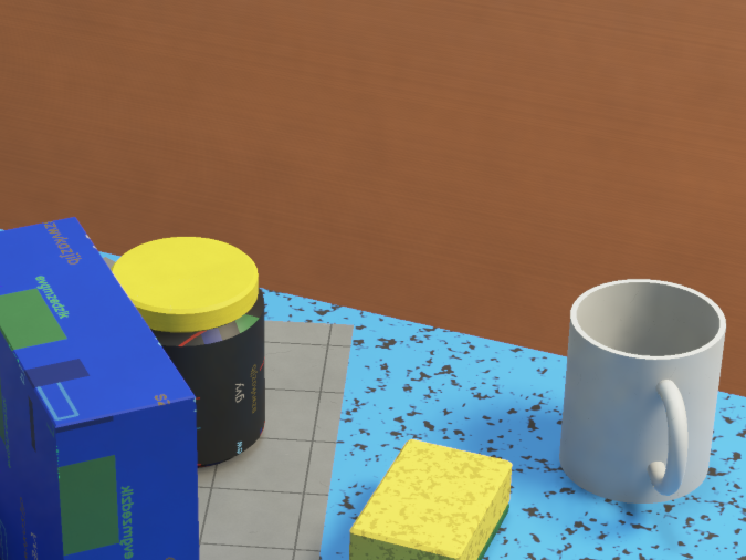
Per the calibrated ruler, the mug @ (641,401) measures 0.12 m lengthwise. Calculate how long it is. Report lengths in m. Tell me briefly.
0.12 m.
